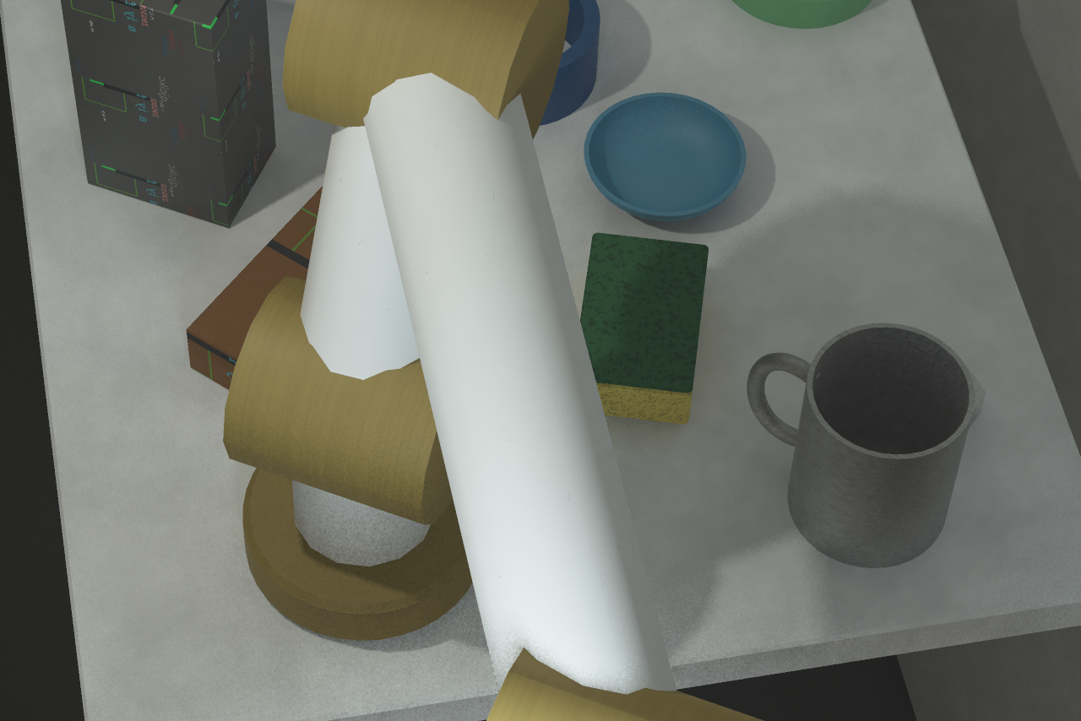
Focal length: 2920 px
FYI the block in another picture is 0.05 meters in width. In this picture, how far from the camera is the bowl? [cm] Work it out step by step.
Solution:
Real size ≈ 9.7 cm
Edge pixels: (584, 156), (745, 156)
Size in pixels = 745 − 584 = 161 px
Distance = focal length × real size / size in pixels = 2920 × 9.7 / 161 = 175.9 cm
